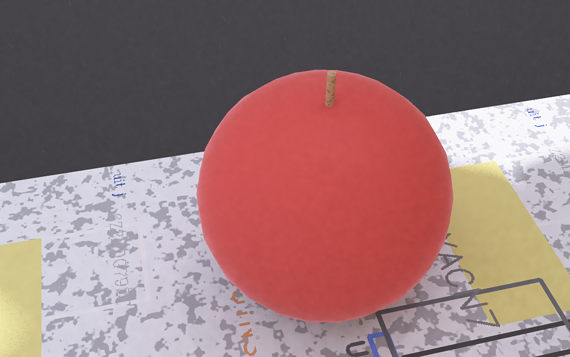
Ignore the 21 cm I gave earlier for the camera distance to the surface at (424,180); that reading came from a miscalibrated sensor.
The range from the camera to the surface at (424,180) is 18.8 cm.
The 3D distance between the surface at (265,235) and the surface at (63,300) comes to 8.6 cm.
